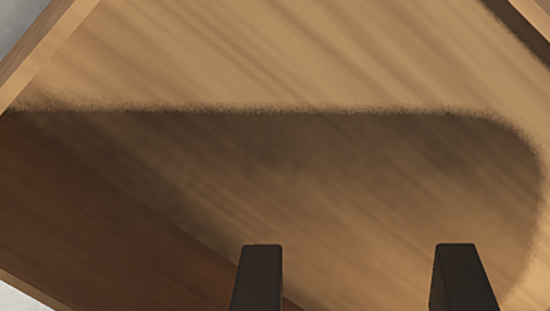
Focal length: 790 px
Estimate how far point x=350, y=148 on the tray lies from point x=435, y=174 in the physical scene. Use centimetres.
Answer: about 1.8 centimetres
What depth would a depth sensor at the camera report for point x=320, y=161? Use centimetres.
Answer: about 15.4 centimetres
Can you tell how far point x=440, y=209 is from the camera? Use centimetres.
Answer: about 16 centimetres
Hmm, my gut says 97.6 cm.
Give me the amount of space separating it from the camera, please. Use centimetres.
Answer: about 16 centimetres
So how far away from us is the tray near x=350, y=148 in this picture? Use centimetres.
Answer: about 15.2 centimetres
